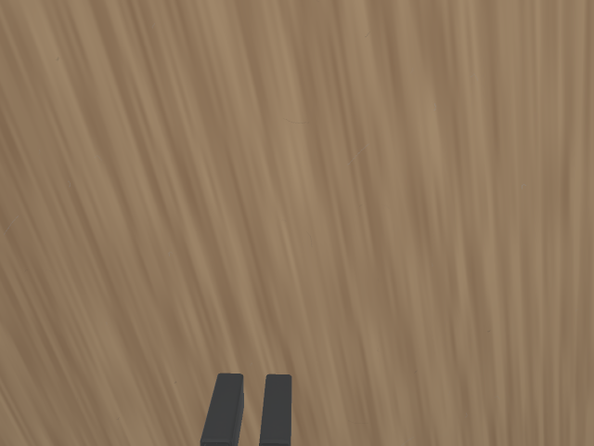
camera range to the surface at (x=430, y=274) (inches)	7.5
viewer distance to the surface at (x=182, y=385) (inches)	8.3
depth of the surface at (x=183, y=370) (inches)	8.2
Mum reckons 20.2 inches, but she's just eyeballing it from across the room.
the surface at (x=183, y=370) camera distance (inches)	8.2
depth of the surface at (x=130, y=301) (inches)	7.7
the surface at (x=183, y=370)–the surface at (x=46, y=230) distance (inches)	3.6
